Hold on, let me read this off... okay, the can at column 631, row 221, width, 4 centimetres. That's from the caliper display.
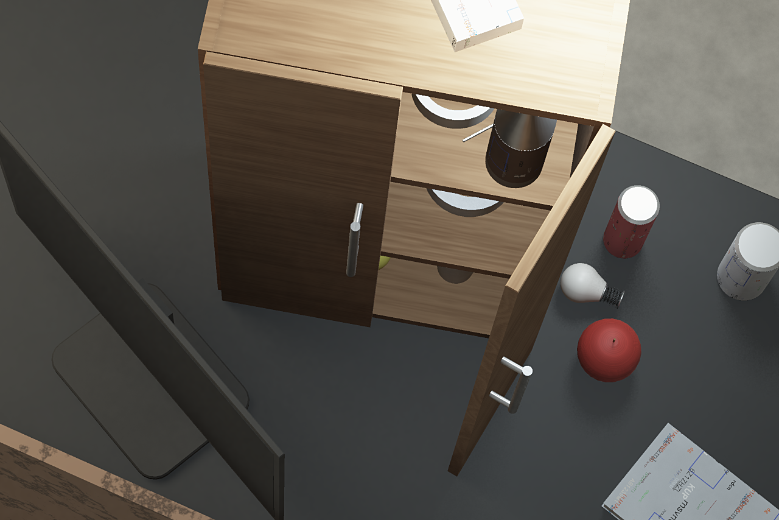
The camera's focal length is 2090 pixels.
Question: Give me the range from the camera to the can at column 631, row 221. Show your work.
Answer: Actual size ≈ 4.0 cm, as given
Opposite edges: (612, 213), (649, 230)
Size in the image = √((649 - 612)² + (230 - 213)²) = 41 px
Distance from the camera = focal length · actual size / size in the image = 2090 · 4.0 / 41 = 203.9 cm
